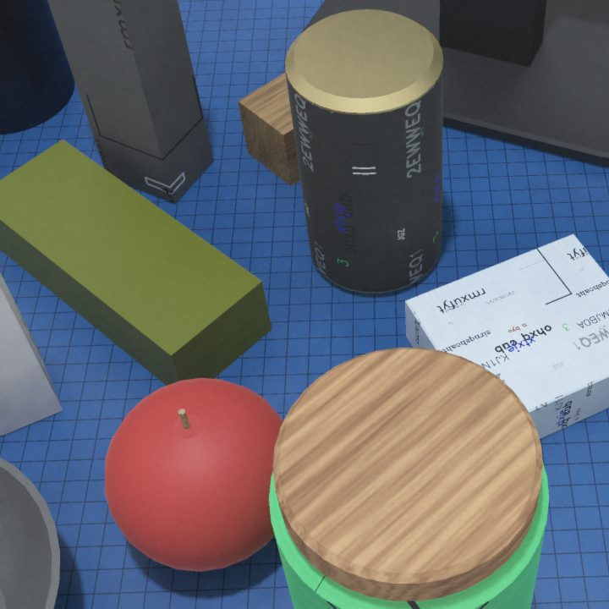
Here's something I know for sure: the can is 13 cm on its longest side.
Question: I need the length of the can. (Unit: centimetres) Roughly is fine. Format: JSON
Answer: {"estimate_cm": 13}

